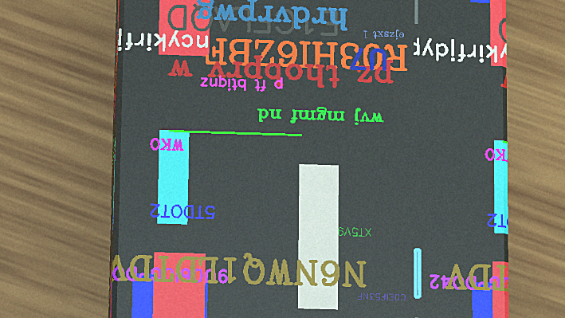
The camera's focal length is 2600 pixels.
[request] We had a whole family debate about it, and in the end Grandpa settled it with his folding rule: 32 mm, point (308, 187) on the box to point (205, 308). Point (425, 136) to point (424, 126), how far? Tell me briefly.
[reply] 2 mm
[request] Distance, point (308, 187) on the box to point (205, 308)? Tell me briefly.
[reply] 32 mm
